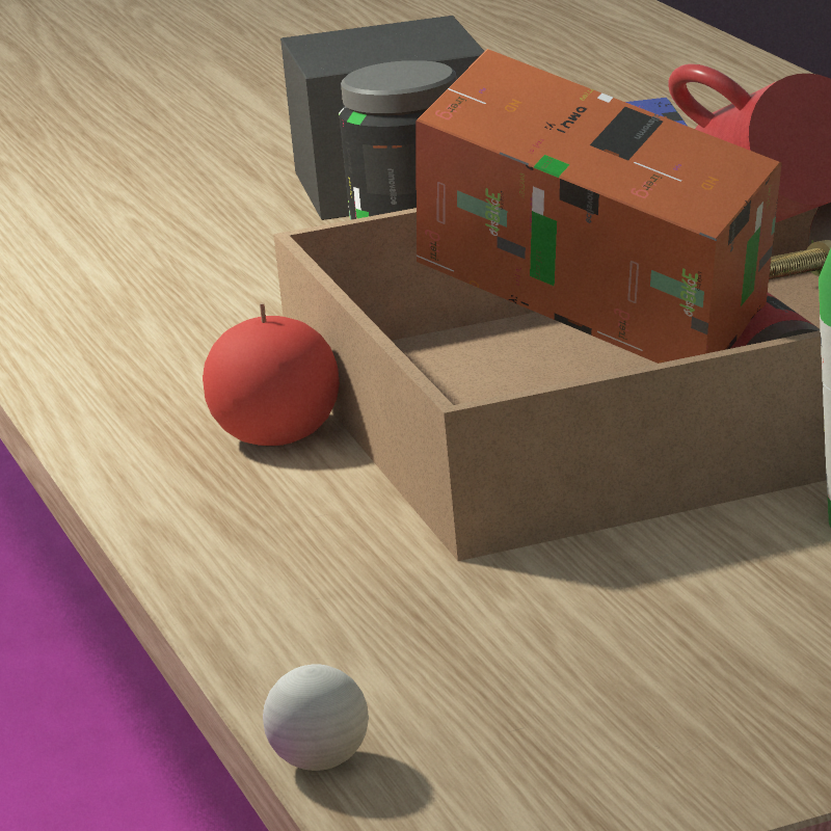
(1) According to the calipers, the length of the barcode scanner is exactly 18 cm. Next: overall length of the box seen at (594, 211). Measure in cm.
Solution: 18.7 cm.
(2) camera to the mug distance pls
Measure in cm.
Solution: 156 cm.
